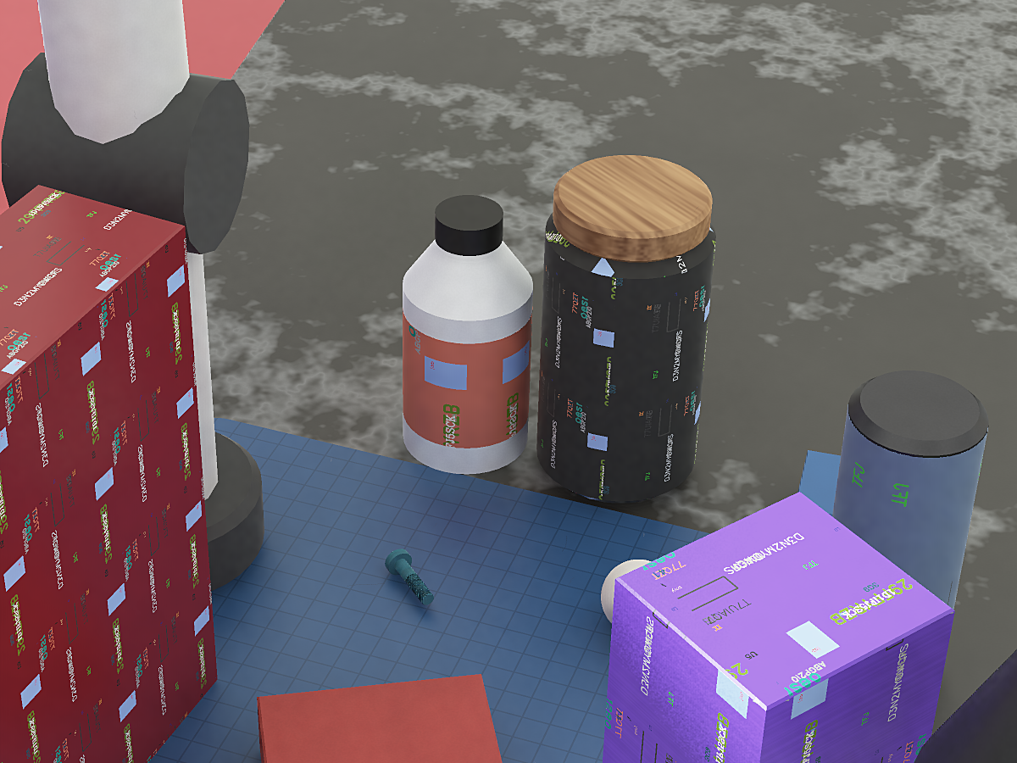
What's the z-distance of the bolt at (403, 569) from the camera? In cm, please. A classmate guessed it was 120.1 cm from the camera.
94.4 cm
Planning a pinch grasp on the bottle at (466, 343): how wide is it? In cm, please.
5.7 cm
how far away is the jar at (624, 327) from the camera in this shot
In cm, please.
93.4 cm
